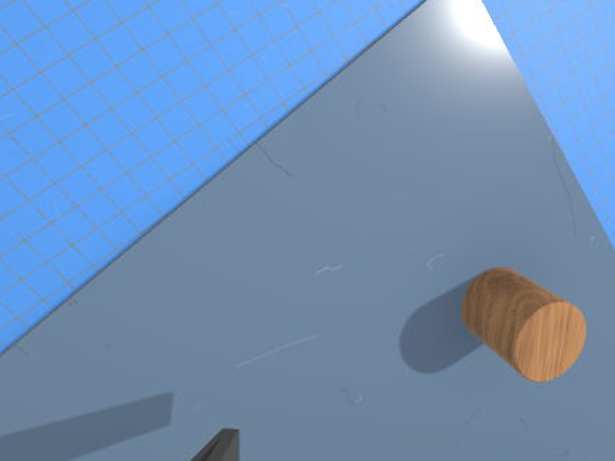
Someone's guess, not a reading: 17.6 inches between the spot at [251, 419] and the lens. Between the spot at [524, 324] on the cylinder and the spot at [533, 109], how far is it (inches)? 3.3 inches
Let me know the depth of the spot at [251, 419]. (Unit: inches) 8.6 inches
